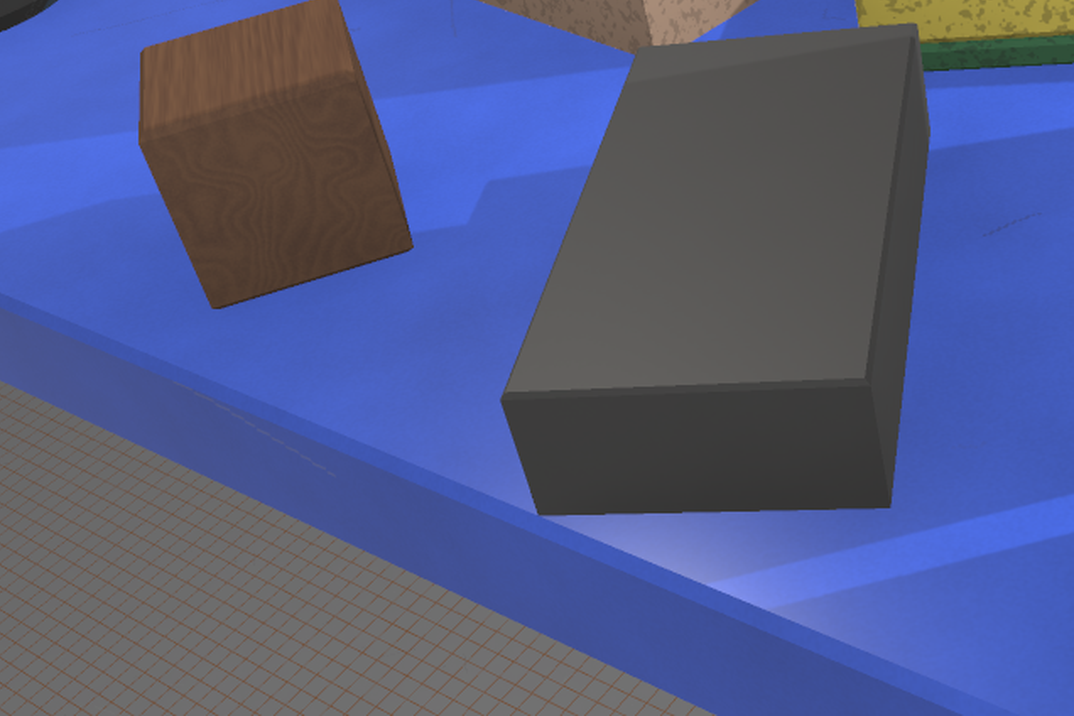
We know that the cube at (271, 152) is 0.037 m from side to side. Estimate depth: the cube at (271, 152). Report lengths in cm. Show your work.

True size ≈ 3.7 cm (given)
Endpoints: (157, 185), (378, 118)
Size in pixels = √((378 - 157)² + (185 - 118)²) = 231 px
Focal length ≈ 1680 px
Depth = focal length × true size / size in pixels = 1680 × 3.7 / 231 = 26.9 cm
